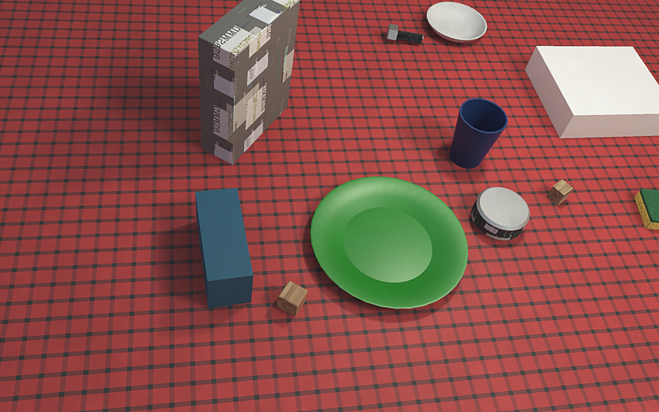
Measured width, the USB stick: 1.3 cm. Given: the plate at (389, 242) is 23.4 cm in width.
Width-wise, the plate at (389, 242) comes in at 23.4 cm.
